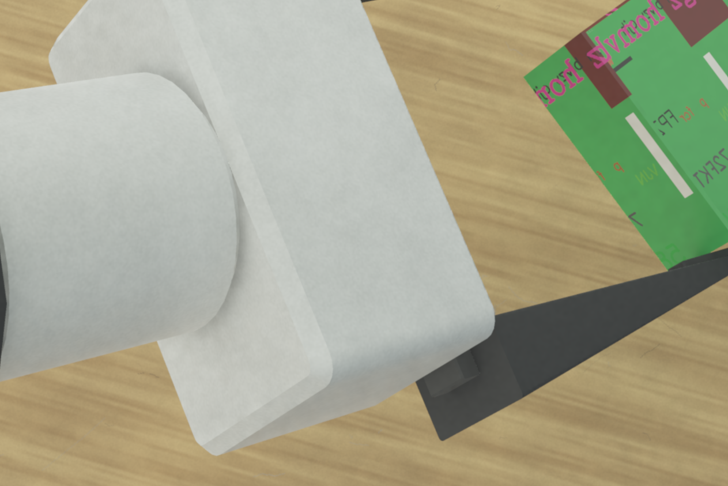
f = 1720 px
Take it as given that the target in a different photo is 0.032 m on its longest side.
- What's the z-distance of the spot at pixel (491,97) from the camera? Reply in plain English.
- Along the camera's viewing axis, the spot at pixel (491,97) is 0.633 m out.
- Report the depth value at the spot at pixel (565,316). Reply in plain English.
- The camera sees the spot at pixel (565,316) at a depth of 0.419 m.
